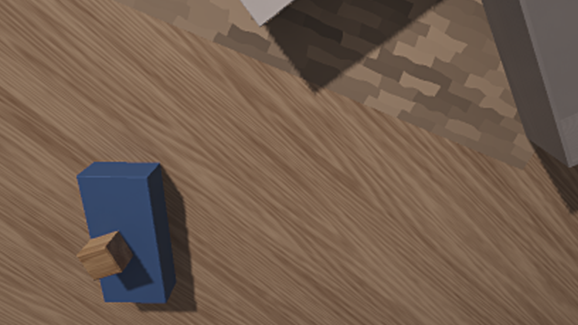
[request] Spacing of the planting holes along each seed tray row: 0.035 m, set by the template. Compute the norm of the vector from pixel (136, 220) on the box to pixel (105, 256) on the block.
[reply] 0.042 m
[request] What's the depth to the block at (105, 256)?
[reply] 0.407 m
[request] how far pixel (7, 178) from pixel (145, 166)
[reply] 0.147 m
